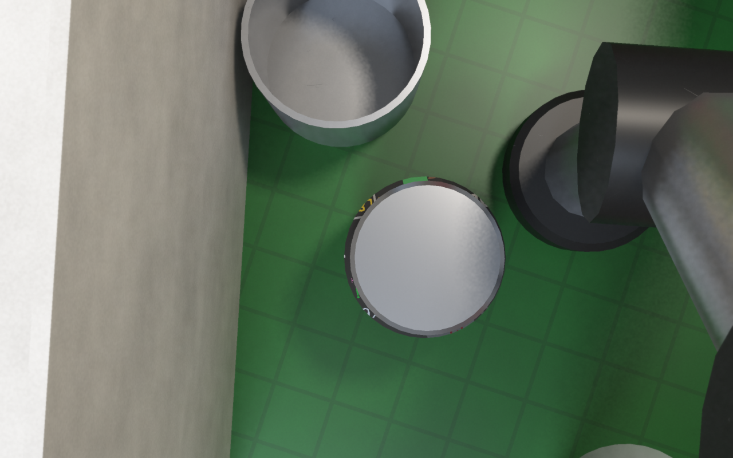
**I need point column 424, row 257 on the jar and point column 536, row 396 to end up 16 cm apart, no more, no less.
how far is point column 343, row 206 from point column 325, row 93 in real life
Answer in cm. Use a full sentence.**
Point column 325, row 93 and point column 343, row 206 are 5.8 cm apart.

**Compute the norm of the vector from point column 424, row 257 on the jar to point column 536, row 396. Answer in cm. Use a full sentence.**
As the crow flies, point column 424, row 257 on the jar to point column 536, row 396 is 14.3 cm.

